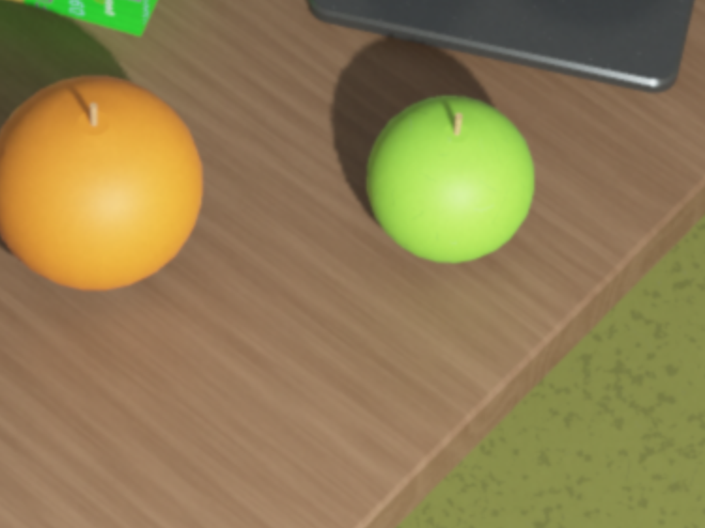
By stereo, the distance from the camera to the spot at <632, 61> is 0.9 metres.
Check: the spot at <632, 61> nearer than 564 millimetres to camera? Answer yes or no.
No
